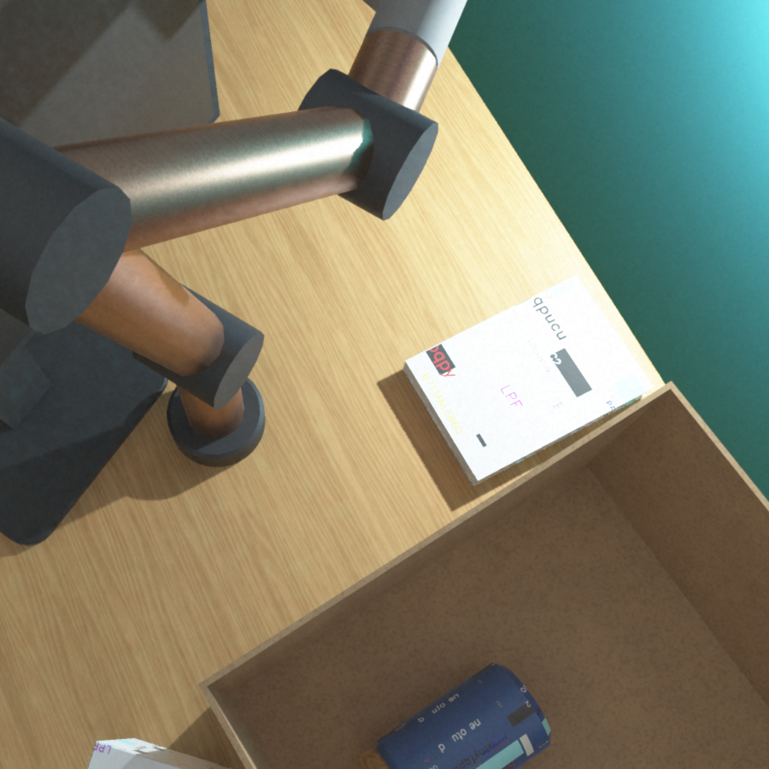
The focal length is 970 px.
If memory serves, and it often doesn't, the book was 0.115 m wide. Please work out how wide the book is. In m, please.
Approximately 0.134 m.

